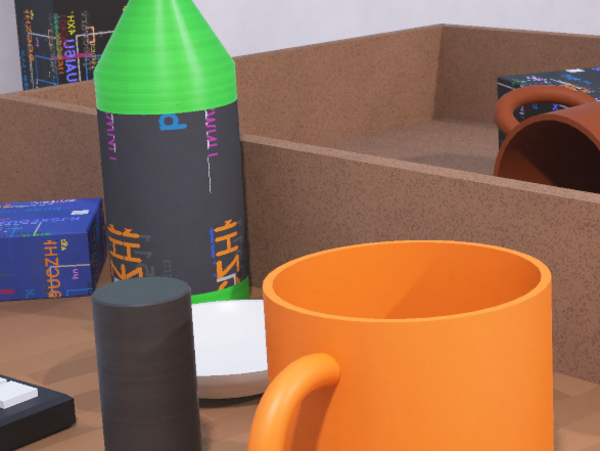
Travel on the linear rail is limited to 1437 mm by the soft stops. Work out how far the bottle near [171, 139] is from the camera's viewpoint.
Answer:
The camera is 683 mm from the bottle near [171, 139].
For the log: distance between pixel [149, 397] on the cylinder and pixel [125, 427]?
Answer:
Around 14 mm.
